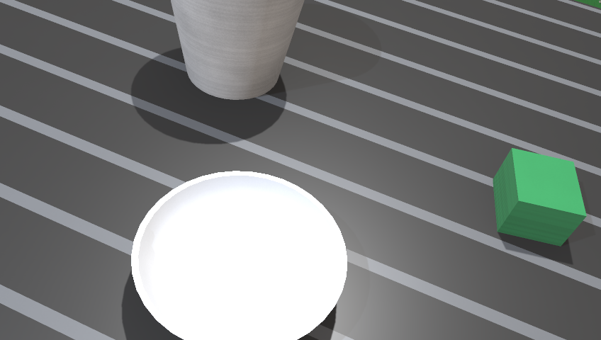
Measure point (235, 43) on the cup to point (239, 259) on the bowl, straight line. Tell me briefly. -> Estimated: 12.7 cm.
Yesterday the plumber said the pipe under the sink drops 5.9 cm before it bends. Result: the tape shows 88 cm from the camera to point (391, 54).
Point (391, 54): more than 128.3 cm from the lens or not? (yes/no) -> no
